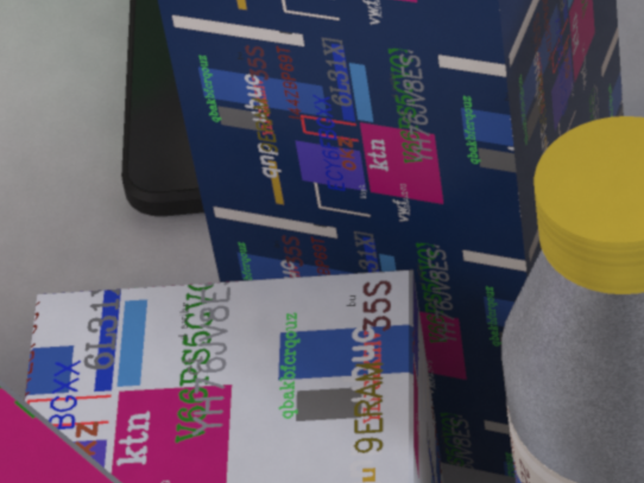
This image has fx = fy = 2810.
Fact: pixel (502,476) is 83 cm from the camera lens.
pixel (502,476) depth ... 83 cm
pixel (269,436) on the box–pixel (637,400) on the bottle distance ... 11 cm
